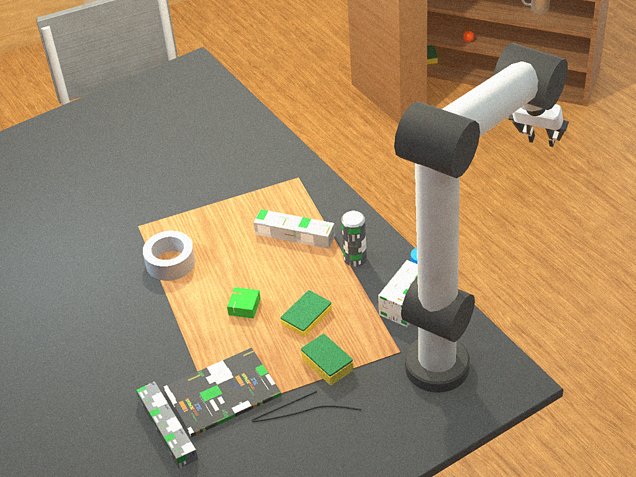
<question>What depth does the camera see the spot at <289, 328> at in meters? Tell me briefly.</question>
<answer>About 2.54 m.</answer>
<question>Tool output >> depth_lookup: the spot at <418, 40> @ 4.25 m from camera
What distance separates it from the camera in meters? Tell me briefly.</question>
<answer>I'll go with the given 4.25 m.</answer>
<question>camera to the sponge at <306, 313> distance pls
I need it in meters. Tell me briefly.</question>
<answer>Depth: 2.55 m.</answer>
